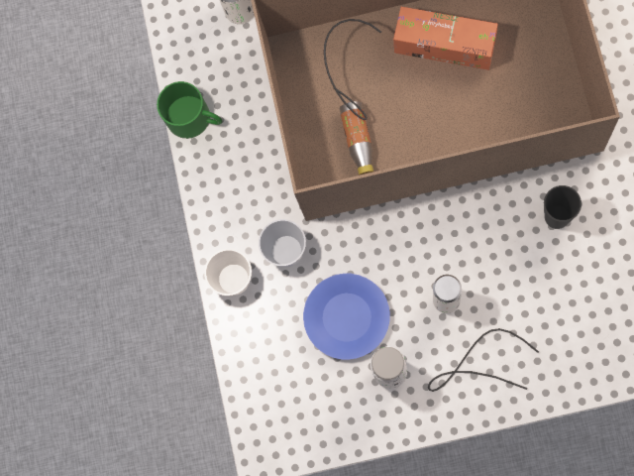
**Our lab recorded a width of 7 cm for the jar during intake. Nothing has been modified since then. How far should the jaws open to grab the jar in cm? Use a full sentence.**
The jar has a width of 7 cm.

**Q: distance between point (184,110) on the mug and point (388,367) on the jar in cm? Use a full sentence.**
The Euclidean distance from point (184,110) on the mug to point (388,367) on the jar measures 76 cm.

